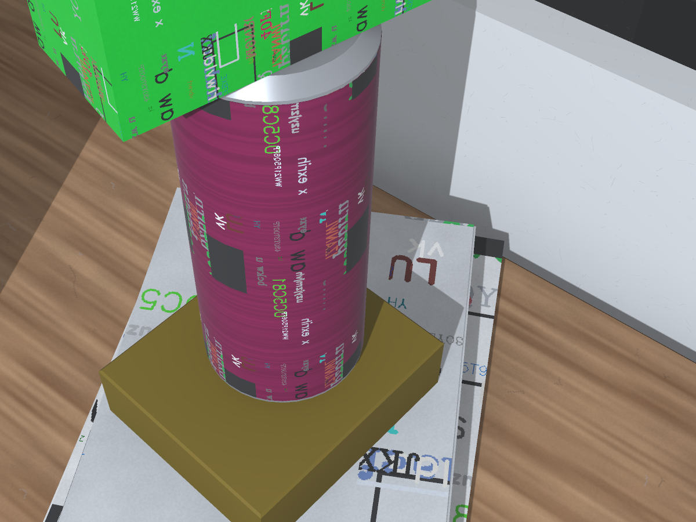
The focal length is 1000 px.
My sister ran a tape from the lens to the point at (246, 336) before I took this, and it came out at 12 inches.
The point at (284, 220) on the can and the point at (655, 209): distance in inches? roughly 7.9 inches
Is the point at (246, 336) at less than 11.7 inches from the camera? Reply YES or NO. NO
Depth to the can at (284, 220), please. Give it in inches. roughly 10.3 inches
